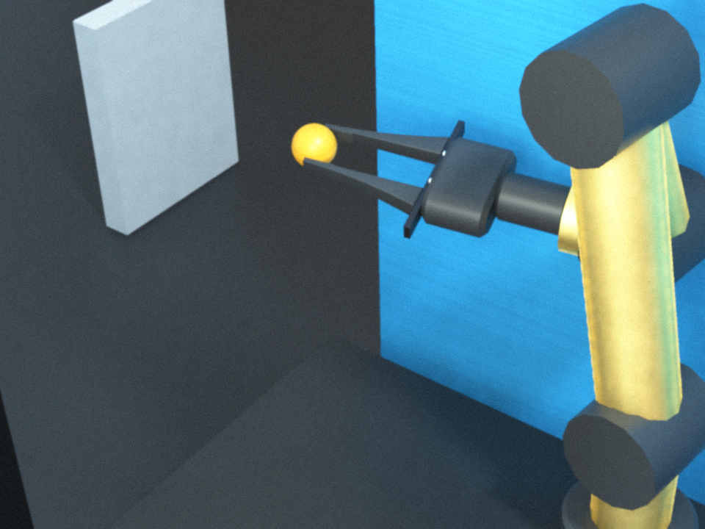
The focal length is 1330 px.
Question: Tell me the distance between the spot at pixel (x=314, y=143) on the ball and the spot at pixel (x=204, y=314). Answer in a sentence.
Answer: Measured point to point, the spot at pixel (x=314, y=143) on the ball and the spot at pixel (x=204, y=314) are 1651 millimetres apart.

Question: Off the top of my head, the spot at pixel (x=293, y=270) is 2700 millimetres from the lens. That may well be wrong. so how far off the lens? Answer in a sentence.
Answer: The spot at pixel (x=293, y=270) has a depth from the camera of 2885 millimetres.

